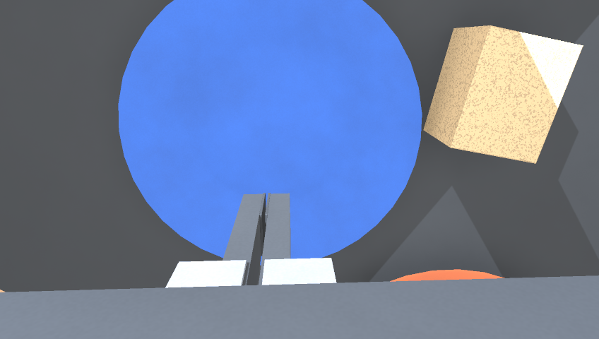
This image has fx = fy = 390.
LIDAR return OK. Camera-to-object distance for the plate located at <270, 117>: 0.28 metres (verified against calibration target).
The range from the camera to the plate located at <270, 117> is 0.28 metres.
